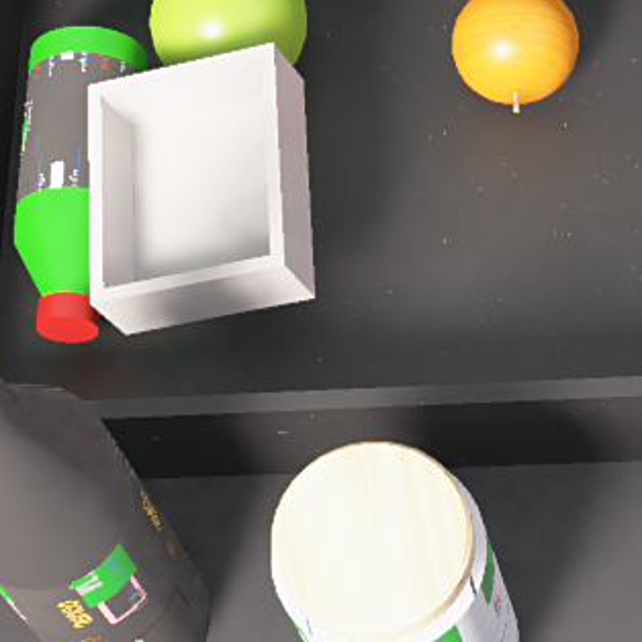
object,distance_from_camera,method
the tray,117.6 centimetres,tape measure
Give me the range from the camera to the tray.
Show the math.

Depth = 117.6 cm (your figure)
Answer: 117.6 cm
